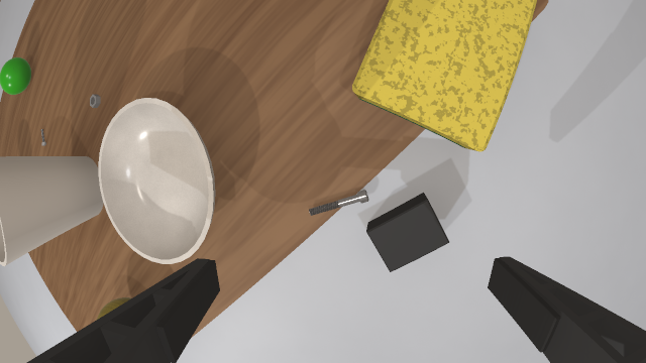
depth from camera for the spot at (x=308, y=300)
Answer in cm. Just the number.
17
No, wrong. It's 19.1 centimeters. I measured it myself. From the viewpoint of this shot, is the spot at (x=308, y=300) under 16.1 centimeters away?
no
